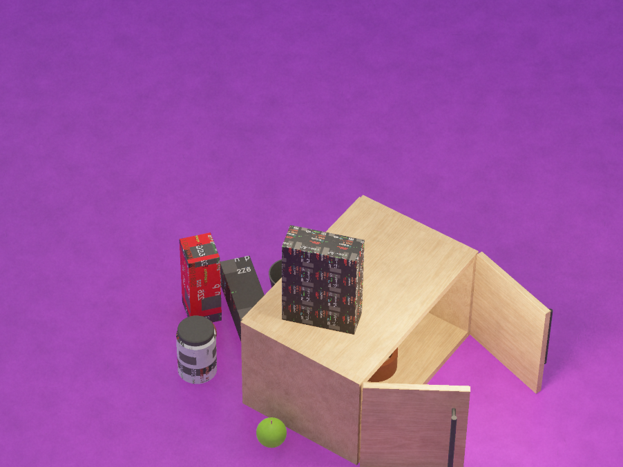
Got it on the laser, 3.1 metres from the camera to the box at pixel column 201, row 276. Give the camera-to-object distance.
3.1 metres.
